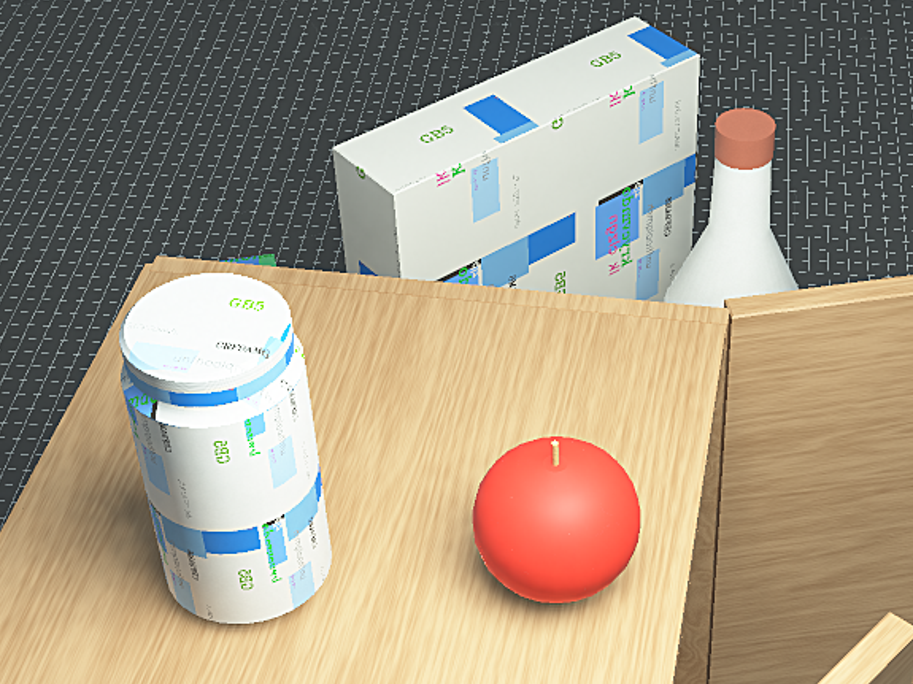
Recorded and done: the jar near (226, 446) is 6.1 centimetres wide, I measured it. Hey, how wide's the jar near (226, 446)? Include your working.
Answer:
True size = 6.1 cm (given)
No estimate is needed, so the answer is 6.1 cm.
